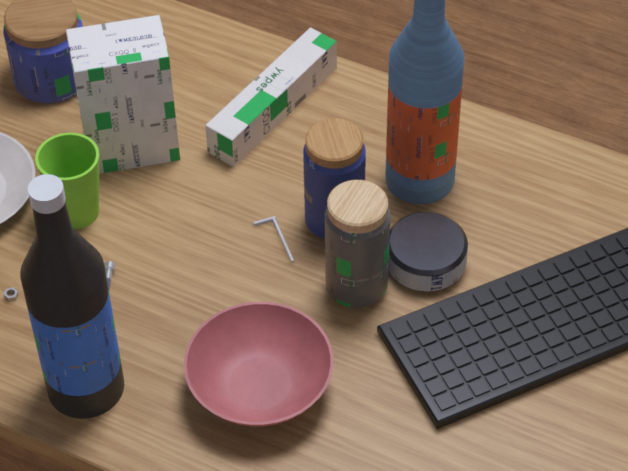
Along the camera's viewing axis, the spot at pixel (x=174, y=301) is 1.77 meters out.
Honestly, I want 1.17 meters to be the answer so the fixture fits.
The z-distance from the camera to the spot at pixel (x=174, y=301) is 1.77 meters.
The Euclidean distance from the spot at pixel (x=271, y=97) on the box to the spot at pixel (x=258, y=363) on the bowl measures 0.33 meters.
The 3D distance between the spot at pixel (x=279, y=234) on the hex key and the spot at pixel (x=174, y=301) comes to 0.14 meters.
